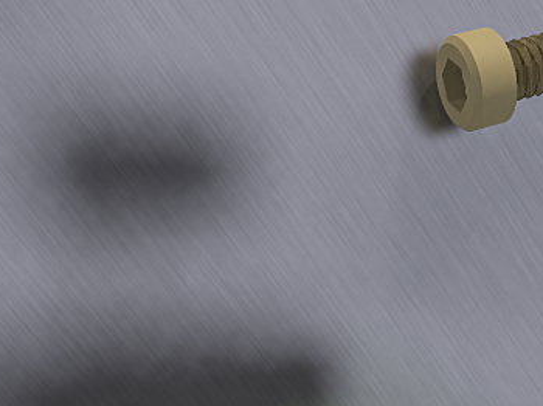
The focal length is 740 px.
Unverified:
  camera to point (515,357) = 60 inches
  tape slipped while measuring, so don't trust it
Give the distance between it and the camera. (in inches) 5.1 inches
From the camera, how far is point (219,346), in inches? 4.7 inches
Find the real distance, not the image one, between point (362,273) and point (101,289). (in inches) 1.6 inches
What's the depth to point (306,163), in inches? 4.8 inches
